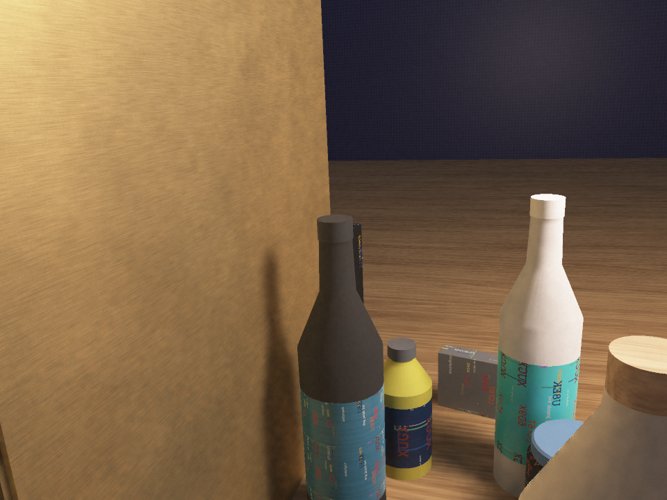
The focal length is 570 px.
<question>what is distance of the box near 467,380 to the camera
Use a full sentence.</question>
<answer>The distance from the camera to the box near 467,380 is 0.71 m.</answer>
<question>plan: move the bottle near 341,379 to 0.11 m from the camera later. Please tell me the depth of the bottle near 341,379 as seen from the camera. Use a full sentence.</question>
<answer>Relative to the camera, the bottle near 341,379 sits at a depth of 0.471 m.</answer>
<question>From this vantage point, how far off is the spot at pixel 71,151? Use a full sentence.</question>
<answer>The depth of the spot at pixel 71,151 is 0.273 m.</answer>
